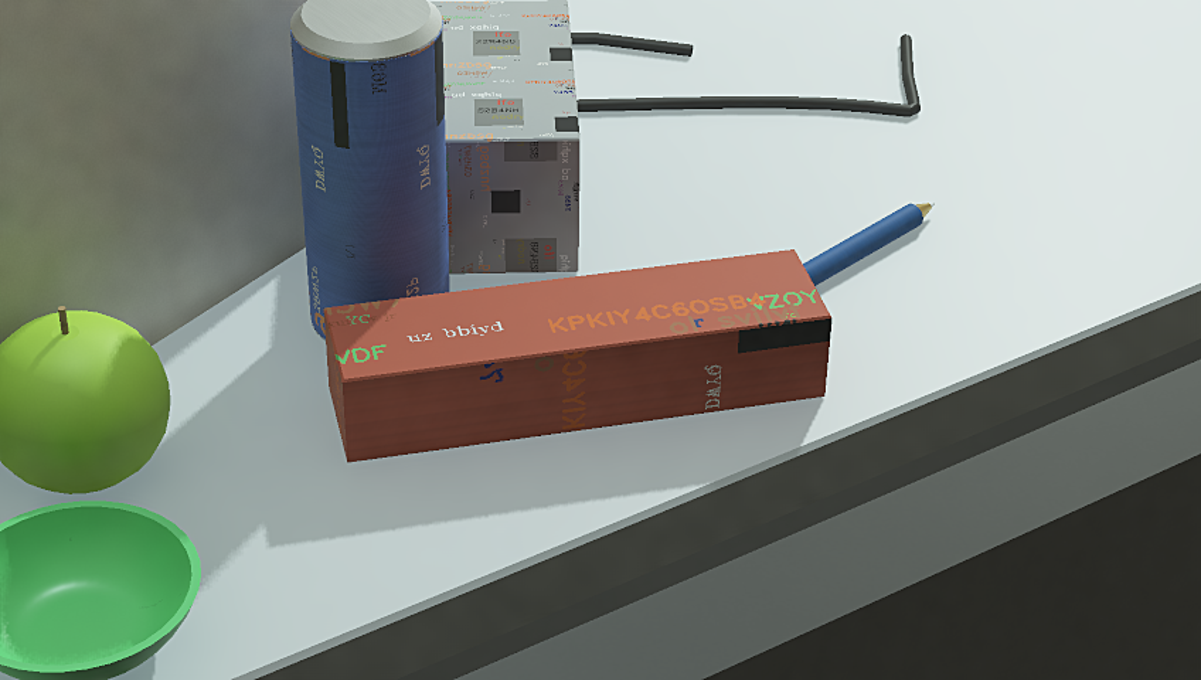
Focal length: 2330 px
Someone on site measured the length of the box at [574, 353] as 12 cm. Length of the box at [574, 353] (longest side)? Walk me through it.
Actual size: about 12.0 cm (from the question)
There's nothing to calculate: the length is 12.0 cm.
